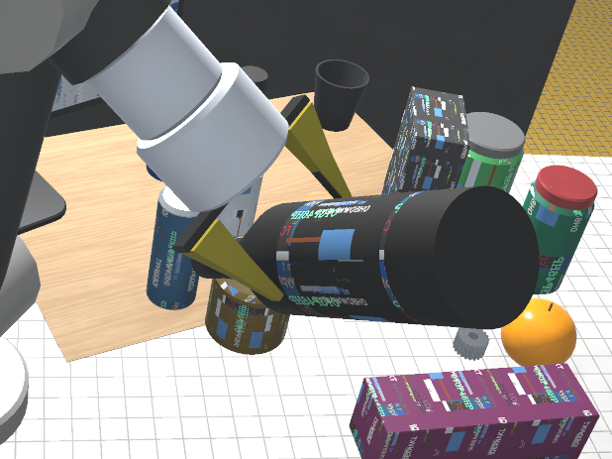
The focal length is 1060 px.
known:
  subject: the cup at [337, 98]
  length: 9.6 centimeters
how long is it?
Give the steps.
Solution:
True span ≈ 9.6 cm (from the question)
No estimate is needed, so the answer is 9.6 cm.
